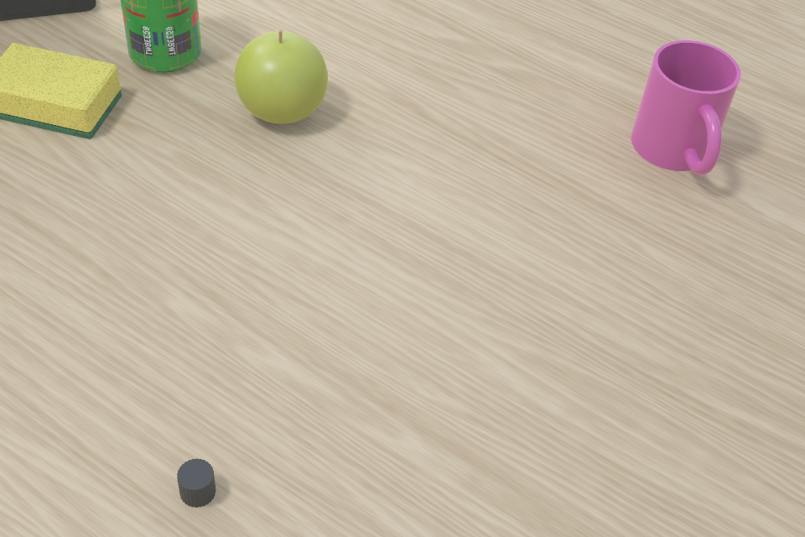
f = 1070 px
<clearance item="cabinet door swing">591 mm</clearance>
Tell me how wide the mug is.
64 mm.
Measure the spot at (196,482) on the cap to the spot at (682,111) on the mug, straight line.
449 mm.
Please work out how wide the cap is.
20 mm.
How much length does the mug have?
100 mm.
